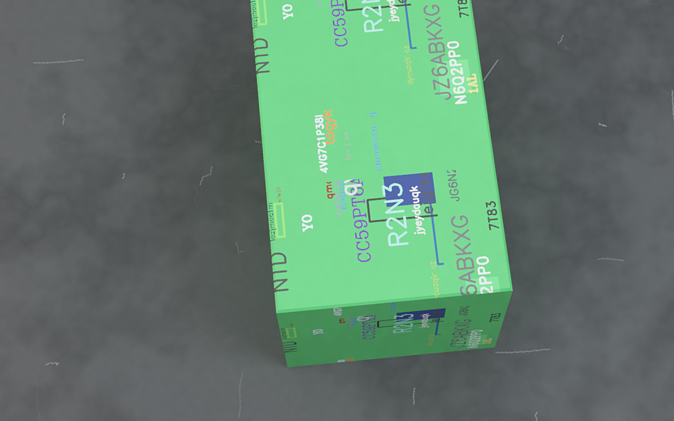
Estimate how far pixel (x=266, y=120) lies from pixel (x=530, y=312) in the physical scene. approximately 12.9cm
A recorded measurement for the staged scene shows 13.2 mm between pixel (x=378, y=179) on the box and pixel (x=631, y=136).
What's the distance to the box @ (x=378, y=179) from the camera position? approximately 48.6cm
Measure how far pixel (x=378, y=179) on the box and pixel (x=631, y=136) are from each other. It looks closer to 13.2cm, so I'd double-check that 13.2 mm.
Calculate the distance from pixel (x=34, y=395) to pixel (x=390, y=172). approximately 16.2cm
